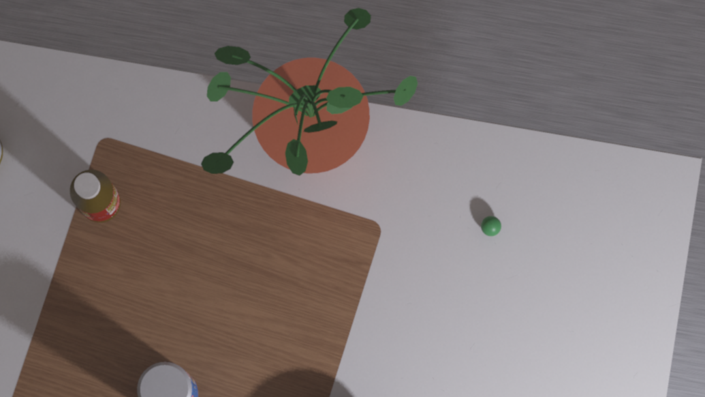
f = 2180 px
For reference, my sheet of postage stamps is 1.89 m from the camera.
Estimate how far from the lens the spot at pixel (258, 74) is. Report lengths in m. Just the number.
3.57

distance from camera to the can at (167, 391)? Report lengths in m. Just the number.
2.63

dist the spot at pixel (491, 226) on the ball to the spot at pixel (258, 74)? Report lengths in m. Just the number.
0.91

